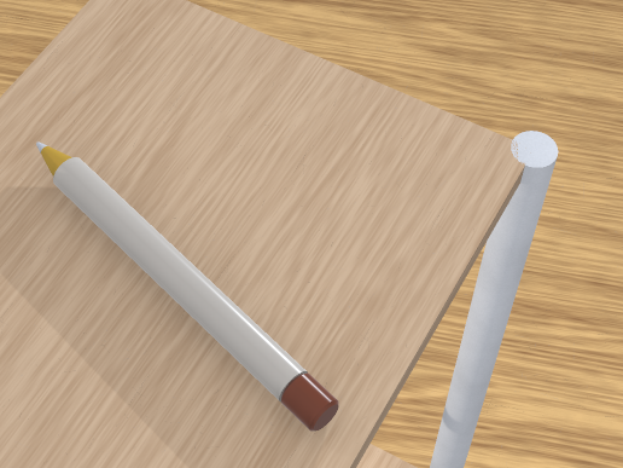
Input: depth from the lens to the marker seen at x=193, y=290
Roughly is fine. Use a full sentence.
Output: The distance from the camera to the marker seen at x=193, y=290 is 43 centimeters.
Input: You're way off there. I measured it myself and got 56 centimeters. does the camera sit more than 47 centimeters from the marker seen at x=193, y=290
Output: Yes
